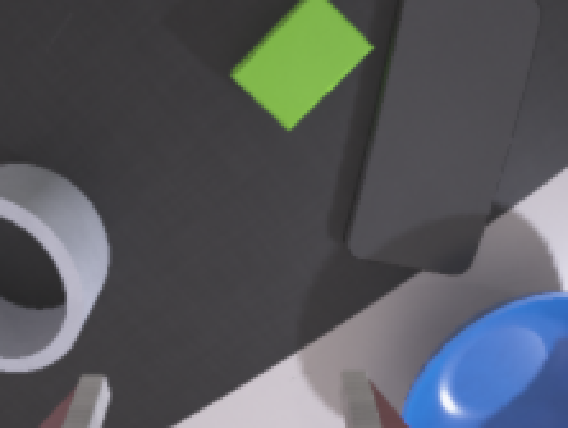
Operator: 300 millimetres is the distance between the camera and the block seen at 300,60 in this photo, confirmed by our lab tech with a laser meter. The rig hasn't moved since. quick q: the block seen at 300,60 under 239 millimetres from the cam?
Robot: No
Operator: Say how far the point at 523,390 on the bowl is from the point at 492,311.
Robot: 145 millimetres
